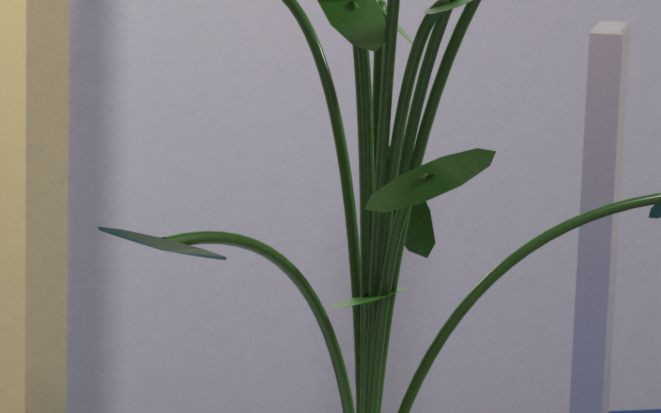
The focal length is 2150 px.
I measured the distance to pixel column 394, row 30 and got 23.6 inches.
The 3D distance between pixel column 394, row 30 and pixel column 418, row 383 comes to 4.5 inches.
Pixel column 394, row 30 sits 23.6 inches from the camera.
